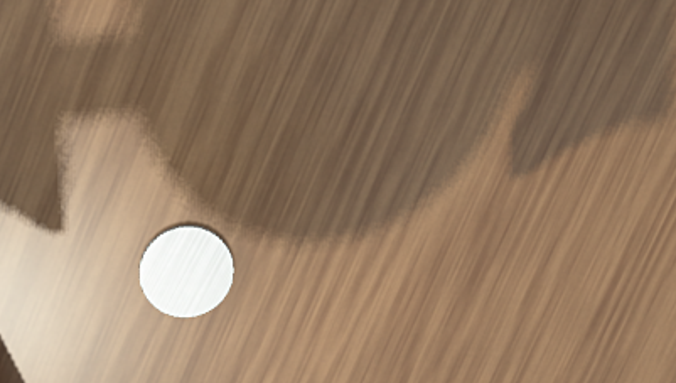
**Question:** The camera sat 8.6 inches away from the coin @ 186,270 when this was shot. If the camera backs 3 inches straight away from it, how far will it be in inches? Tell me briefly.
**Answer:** Going by the figure you gave, it's 11.6 inches.

